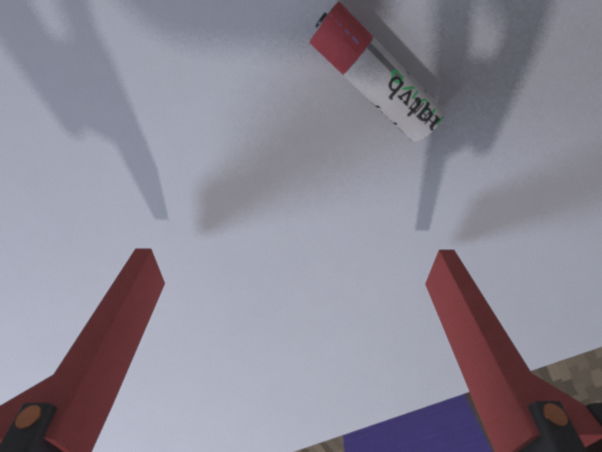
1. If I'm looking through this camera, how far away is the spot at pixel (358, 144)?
0.122 metres
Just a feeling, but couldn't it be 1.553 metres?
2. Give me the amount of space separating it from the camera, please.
0.122 metres
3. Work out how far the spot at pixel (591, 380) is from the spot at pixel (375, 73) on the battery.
1.768 metres
